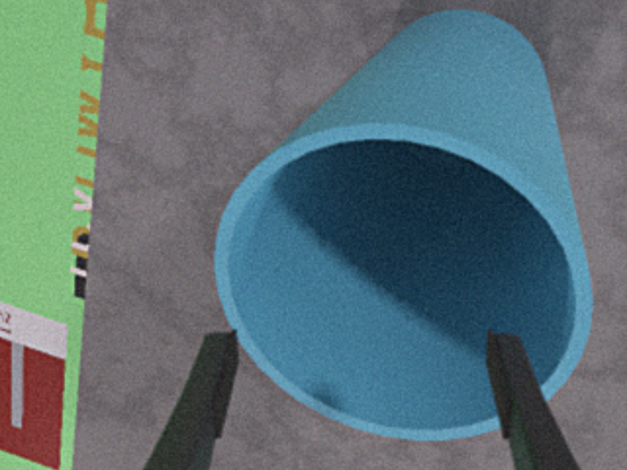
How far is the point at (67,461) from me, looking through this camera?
About 15.8 inches
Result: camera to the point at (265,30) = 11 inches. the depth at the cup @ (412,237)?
About 9.9 inches
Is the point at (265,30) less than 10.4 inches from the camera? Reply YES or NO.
NO
